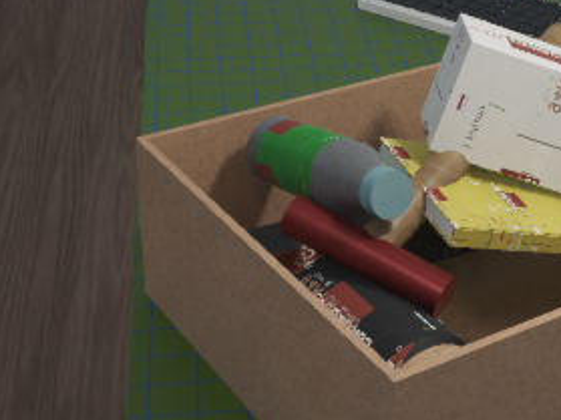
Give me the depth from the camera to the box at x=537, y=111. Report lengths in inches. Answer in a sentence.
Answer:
Measured from the camera, the box at x=537, y=111 is 31.7 inches away.
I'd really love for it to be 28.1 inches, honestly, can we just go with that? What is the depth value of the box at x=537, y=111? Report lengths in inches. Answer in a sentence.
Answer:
Seen from the camera, the box at x=537, y=111 lies at a depth of 31.7 inches.
